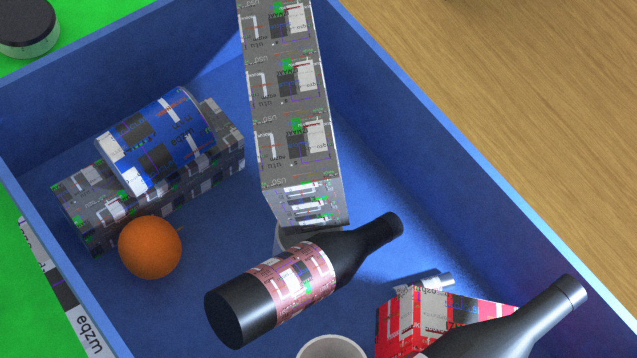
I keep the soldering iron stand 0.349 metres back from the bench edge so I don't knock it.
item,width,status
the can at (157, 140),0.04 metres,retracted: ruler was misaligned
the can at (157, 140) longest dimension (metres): 0.109
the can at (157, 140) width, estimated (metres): 0.072
